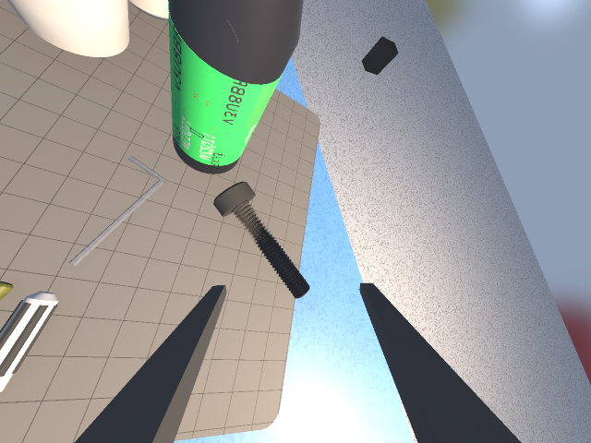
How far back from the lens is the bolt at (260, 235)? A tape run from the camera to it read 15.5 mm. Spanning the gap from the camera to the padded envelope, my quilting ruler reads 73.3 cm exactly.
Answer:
It looks closer to 15.5 cm, so I'd double-check that 15.5 mm.
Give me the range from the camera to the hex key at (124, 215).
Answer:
13.1 cm
